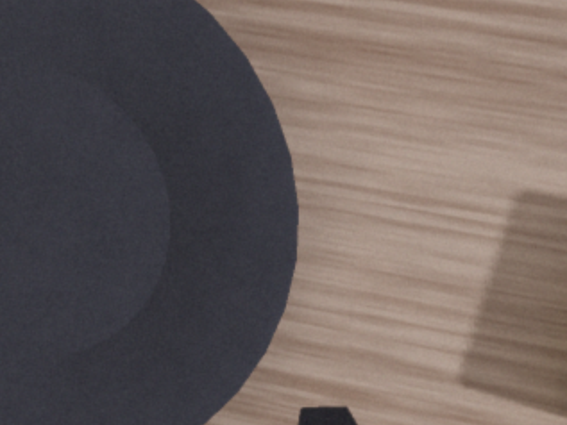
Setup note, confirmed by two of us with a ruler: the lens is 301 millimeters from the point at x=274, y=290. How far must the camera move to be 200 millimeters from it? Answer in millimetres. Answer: 101
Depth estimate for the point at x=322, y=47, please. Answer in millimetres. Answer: 302
